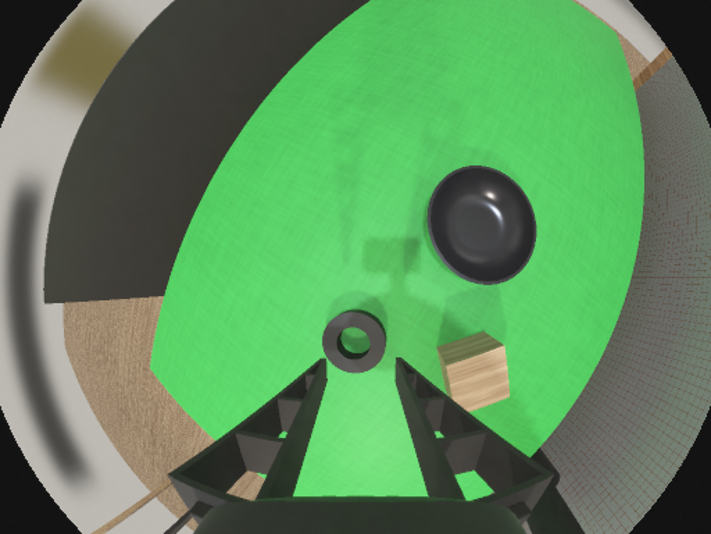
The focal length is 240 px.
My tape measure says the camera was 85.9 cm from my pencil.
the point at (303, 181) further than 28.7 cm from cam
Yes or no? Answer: no
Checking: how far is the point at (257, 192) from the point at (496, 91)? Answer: ~33.3 cm
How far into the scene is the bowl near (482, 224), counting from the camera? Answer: ~20.9 cm
